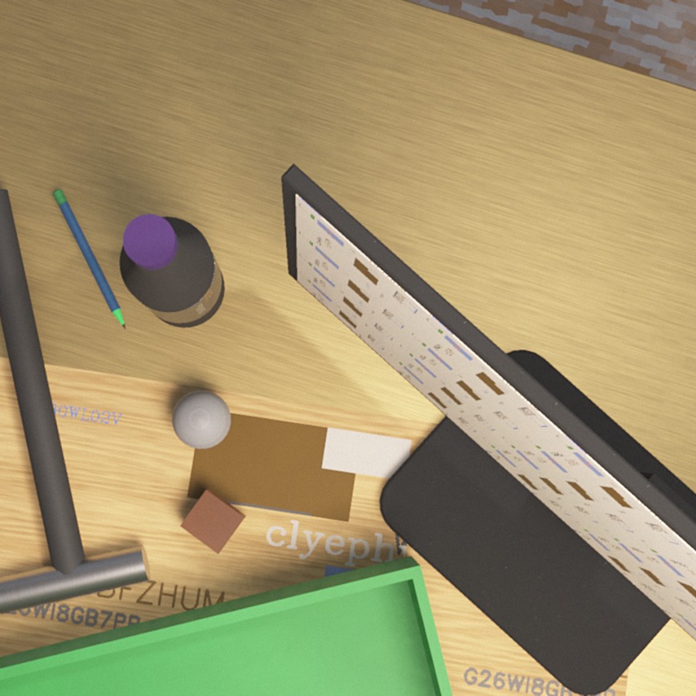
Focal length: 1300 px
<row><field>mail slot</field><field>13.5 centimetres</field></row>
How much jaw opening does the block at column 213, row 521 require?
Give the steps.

Distance ≈ 93.1 cm
Edge pixels: (193, 506), (232, 534)
Apparent size = √((232 - 193)² + (534 - 506)²) = 48 px
Real size = distance × apparent size / focal length = 93.1 × 48 / 1300 = 3.4 cm
